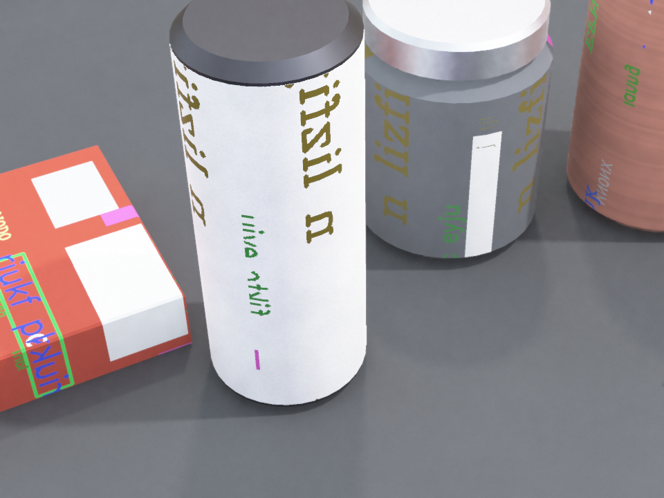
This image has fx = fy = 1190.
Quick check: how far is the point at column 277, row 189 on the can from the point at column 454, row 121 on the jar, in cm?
9.2 centimeters.
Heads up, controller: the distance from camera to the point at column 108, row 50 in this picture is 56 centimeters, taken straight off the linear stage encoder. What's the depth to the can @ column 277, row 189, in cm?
32.9 centimeters.
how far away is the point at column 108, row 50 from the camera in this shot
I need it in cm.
56 centimeters.
